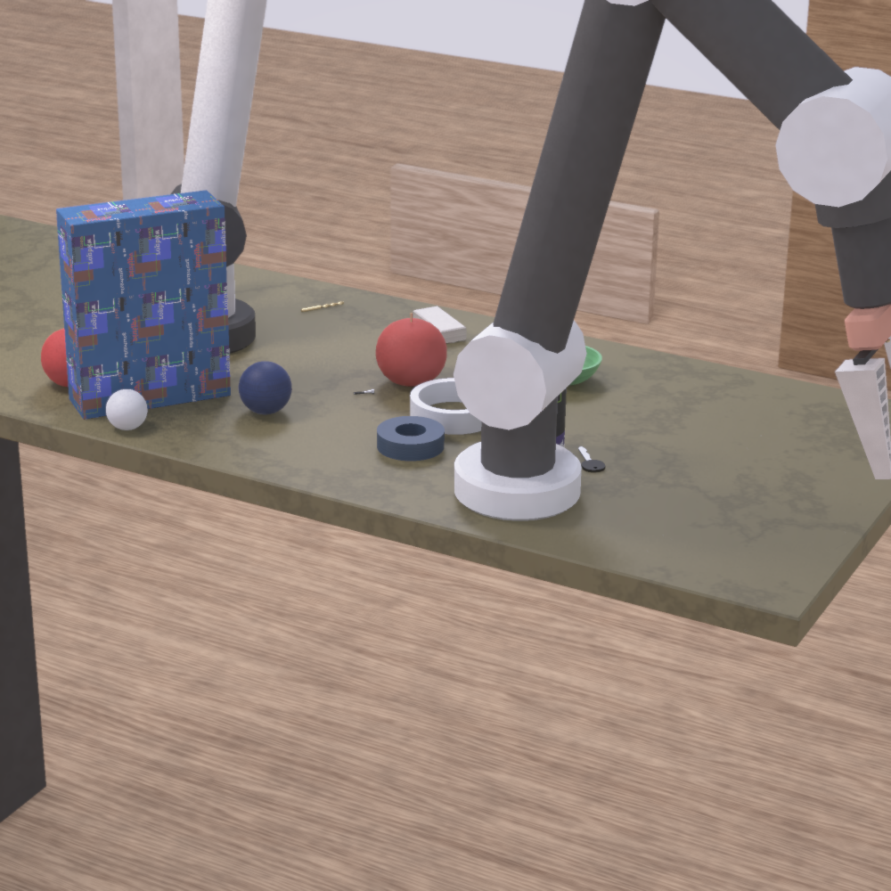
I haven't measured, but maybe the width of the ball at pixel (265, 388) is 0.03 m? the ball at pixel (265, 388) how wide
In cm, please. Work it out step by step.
Distance ≈ 224.2 cm
Edge pixels: (239, 387), (291, 387)
Size in the image = 291 − 239 = 52 px
Focal length ≈ 2130 px
Physical size = distance × size in the image / focal length = 224.2 × 52 / 2130 = 5.5 cm
